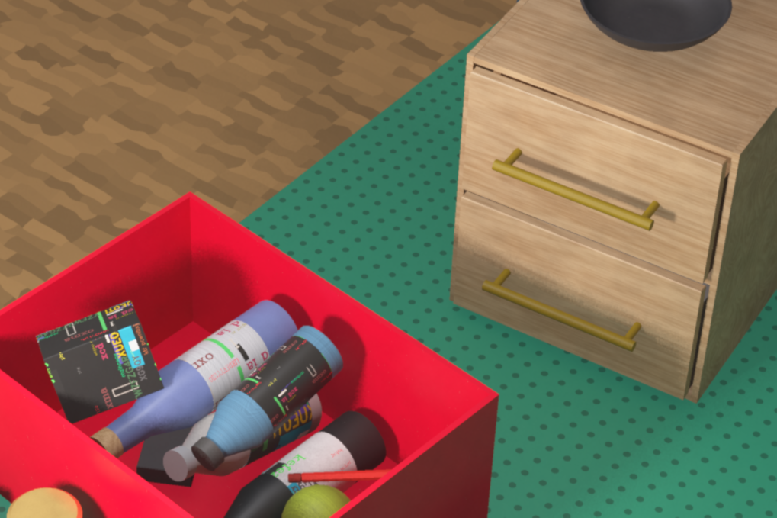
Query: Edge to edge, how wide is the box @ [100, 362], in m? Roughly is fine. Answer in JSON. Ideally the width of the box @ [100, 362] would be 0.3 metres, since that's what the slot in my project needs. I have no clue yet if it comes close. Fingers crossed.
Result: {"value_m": 0.1}
